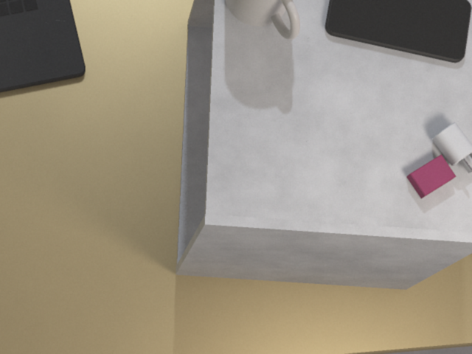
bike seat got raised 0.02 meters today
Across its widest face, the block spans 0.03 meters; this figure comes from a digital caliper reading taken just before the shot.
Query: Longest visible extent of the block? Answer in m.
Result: approximately 0.05 meters
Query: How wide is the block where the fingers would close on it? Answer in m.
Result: 0.03 meters
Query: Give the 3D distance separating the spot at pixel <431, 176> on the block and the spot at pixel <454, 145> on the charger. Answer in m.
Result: approximately 0.04 meters
